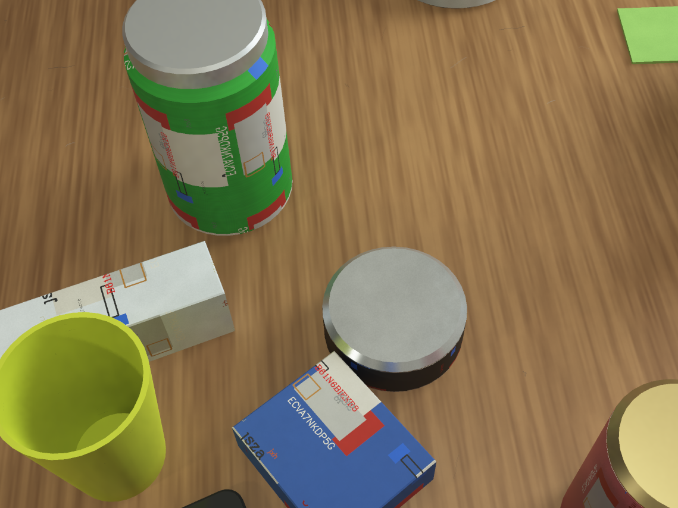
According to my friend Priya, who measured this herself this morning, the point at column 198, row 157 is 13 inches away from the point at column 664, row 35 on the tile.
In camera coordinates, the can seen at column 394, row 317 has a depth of 17 inches.
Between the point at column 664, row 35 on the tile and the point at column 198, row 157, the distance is 13 inches.
